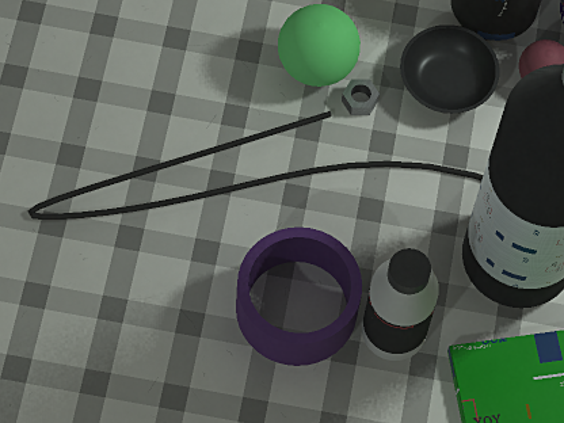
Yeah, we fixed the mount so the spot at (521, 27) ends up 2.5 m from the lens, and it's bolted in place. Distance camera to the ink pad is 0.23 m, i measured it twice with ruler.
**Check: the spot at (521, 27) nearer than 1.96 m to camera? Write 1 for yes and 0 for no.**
0

